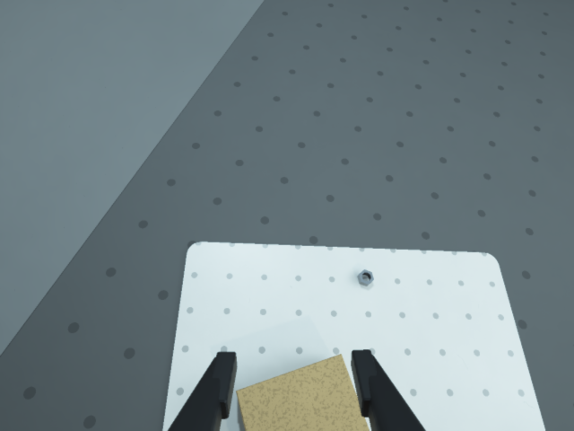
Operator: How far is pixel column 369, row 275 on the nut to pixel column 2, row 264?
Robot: Estimated: 122.9 centimeters.
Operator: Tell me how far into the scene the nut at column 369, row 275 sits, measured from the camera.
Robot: I'd say 33.9 centimeters.
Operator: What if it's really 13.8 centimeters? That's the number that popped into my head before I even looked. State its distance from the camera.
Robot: The depth is 33.9 centimeters.
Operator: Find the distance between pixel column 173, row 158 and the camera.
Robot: Close to 38.5 centimeters.
